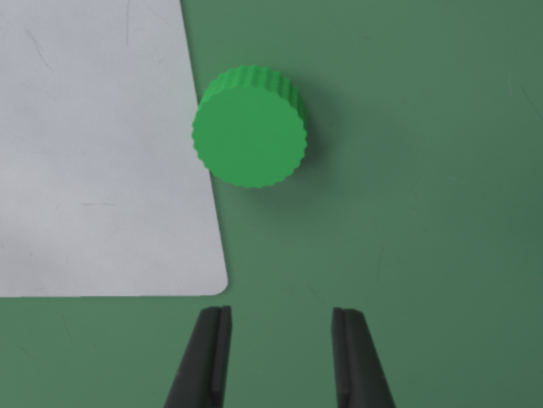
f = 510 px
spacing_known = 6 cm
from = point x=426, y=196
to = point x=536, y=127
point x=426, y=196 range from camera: 26 cm
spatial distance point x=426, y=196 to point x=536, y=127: 6 cm
